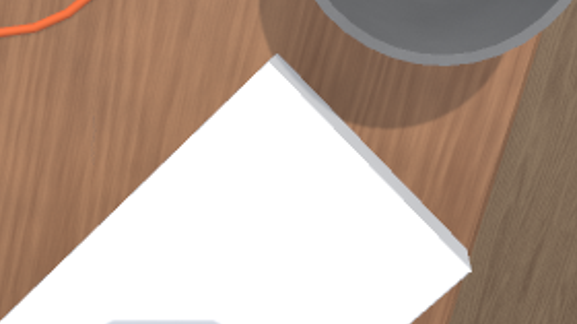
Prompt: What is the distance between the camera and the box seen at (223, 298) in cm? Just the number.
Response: 36.2

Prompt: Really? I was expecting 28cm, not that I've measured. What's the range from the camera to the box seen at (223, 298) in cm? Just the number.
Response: 36.2

